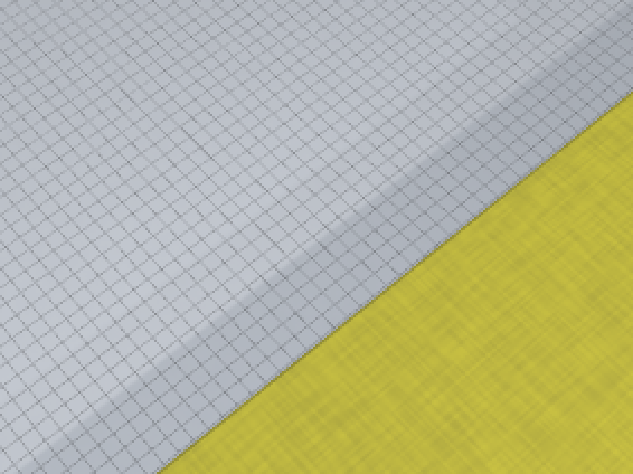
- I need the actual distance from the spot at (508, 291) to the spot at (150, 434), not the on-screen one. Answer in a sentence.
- The direct distance between the spot at (508, 291) and the spot at (150, 434) works out to 89 centimeters.
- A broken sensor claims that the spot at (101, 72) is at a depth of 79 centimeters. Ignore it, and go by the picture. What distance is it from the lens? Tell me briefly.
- The depth of the spot at (101, 72) is 153.8 centimeters.
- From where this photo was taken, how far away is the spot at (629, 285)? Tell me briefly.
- The scene depth at the spot at (629, 285) is 44.1 centimeters.
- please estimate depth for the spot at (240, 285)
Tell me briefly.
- The spot at (240, 285) sits 135.2 centimeters from the camera.
